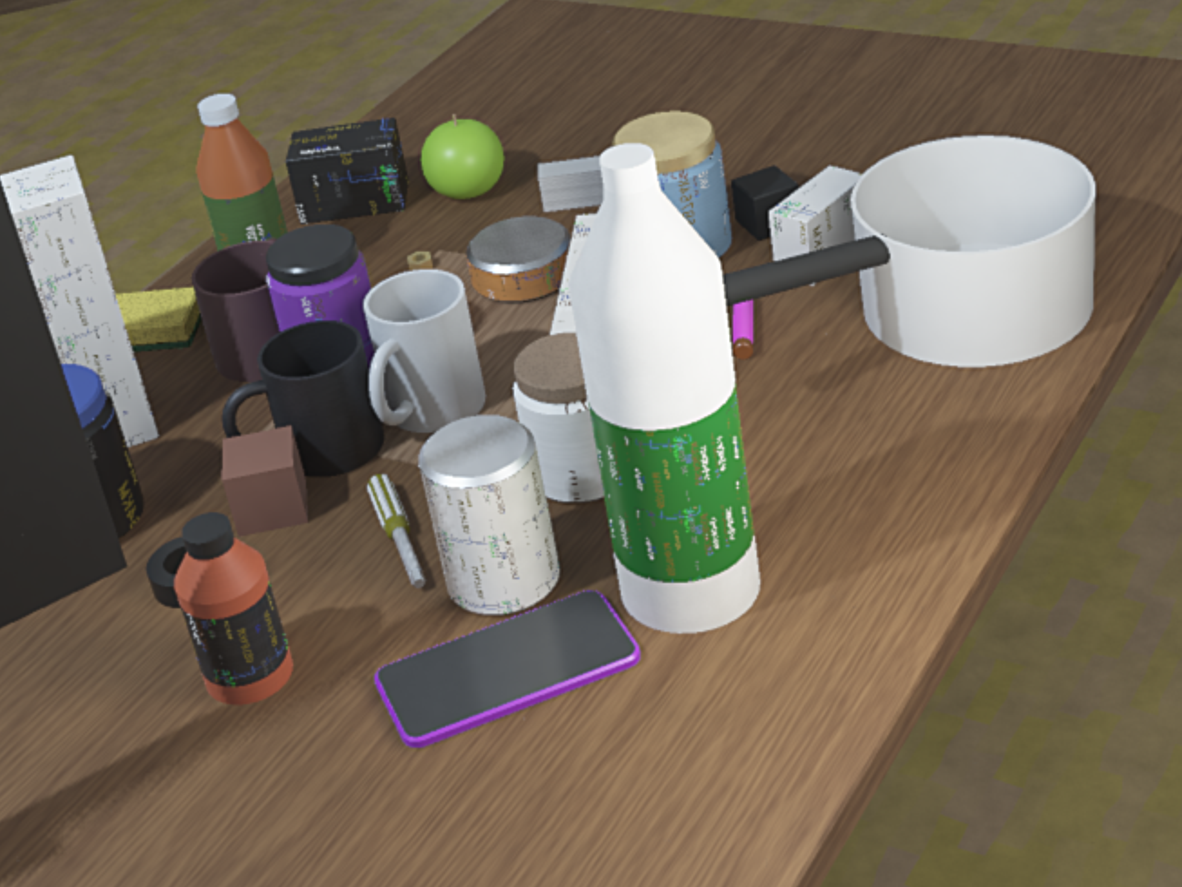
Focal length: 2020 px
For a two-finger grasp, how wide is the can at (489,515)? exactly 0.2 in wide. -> About 0.2 ft, going by the photo. Is 0.2 in a typo?
